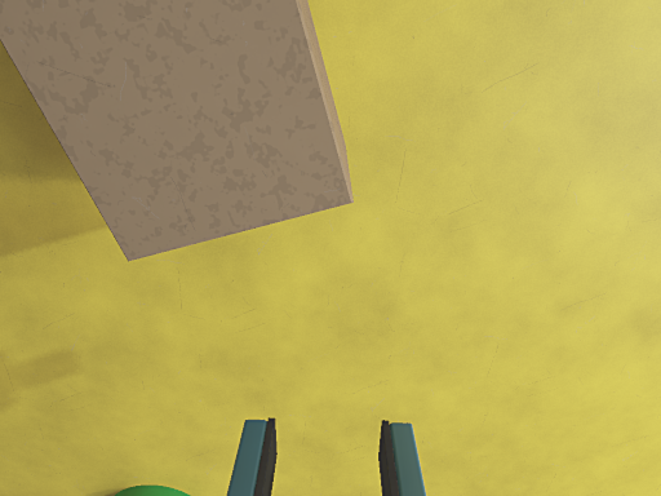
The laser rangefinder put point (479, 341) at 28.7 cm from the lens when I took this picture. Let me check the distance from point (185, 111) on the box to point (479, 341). 23.9 cm.
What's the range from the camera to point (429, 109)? 21.6 cm.
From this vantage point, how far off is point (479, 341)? 28.7 cm.
